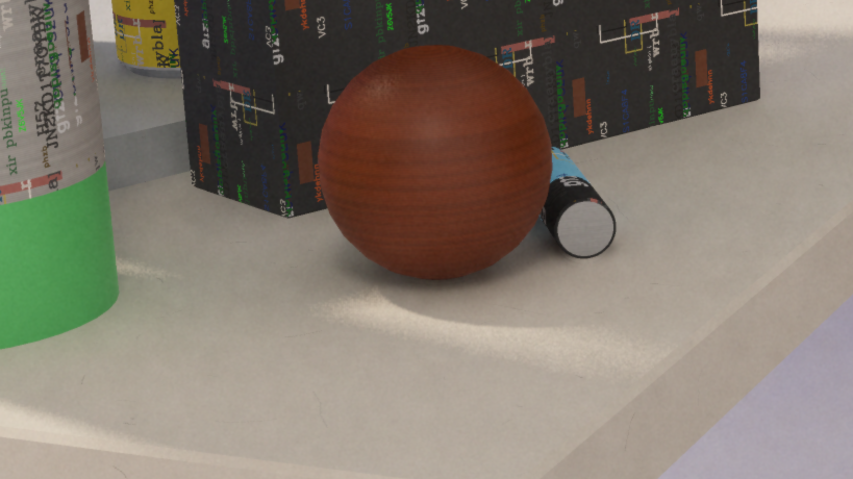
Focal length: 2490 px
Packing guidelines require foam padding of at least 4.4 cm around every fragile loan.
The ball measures 6.6 cm across.
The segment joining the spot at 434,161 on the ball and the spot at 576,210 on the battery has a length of 6.1 cm.
